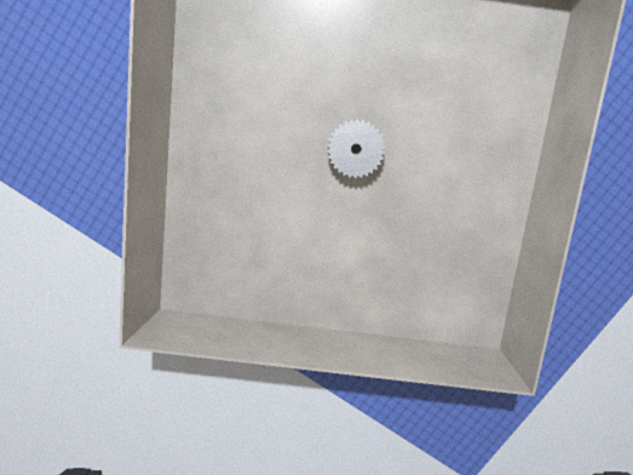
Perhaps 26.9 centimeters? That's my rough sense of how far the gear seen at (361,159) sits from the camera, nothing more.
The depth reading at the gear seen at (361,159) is 37.1 centimeters.
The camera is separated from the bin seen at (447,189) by 39.3 centimeters.
